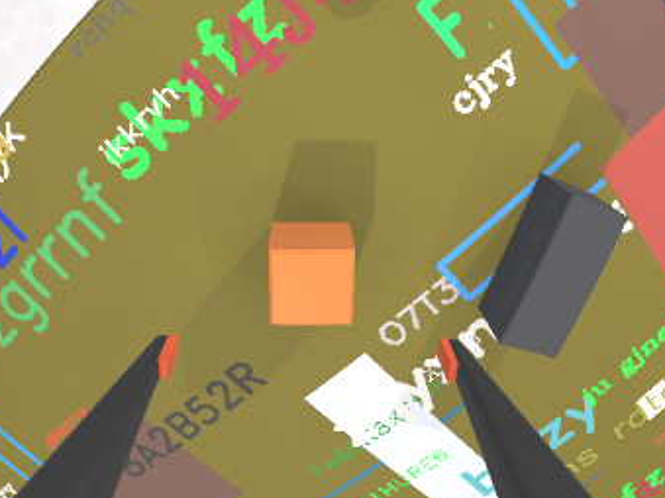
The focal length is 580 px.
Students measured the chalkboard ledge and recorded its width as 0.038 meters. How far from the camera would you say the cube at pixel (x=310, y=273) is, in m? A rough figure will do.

around 0.24 meters

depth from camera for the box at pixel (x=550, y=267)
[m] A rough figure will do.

around 0.24 meters

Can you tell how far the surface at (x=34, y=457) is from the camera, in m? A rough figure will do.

around 0.32 meters

